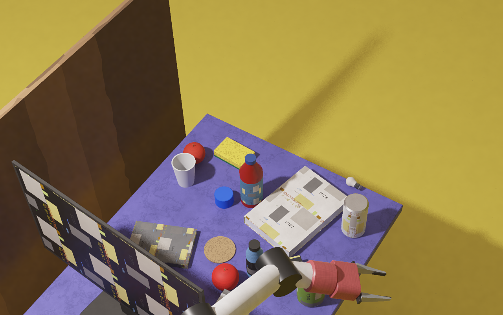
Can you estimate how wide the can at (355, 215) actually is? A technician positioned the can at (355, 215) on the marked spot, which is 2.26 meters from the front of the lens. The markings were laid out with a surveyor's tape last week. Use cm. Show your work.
Distance from the camera ~ 226.0 cm (given)
Edges: (343, 214), (366, 217)
Apparent span = sqrt((366 - 343)**2 + (217 - 214)**2) = 23 px
Focal length ~ 820 px
Actual span = distance from the camera * apparent span / focal length = 226.0 * 23 / 820 = 6.3 cm
